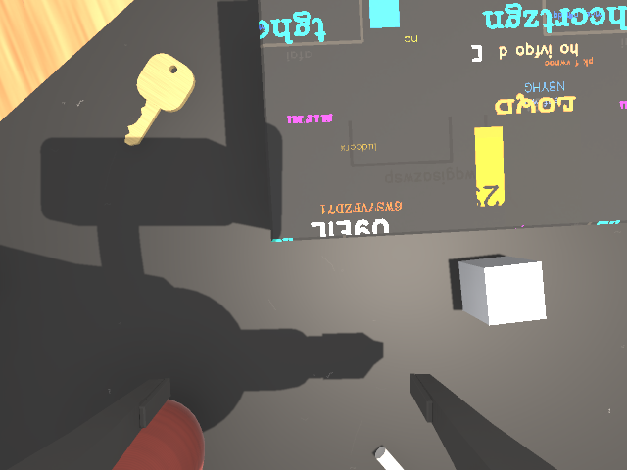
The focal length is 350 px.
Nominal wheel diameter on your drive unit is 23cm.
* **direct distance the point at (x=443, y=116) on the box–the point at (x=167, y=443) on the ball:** 16cm
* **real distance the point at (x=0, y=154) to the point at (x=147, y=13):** 10cm
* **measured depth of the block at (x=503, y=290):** 16cm
